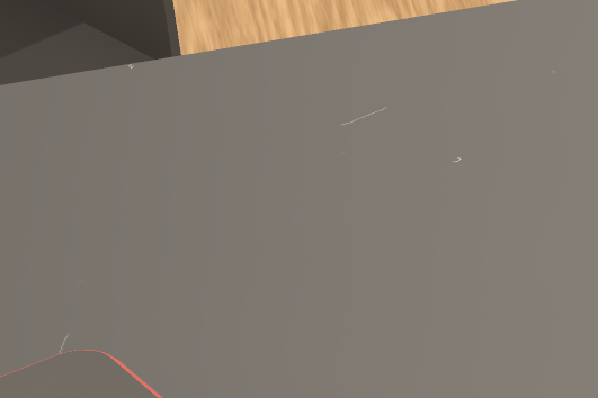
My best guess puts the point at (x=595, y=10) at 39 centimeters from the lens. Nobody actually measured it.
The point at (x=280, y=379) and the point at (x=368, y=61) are 15 centimeters apart.
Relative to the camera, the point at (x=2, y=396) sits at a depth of 98 centimeters.
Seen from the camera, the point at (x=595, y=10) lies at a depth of 113 centimeters.
